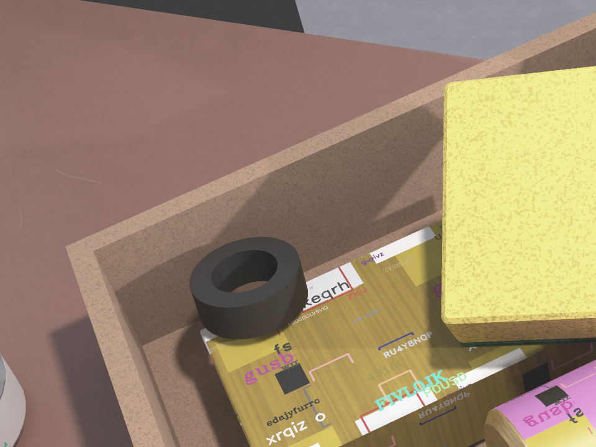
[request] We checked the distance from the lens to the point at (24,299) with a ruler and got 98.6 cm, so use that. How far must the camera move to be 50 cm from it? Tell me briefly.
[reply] That comes to 48.6 cm.
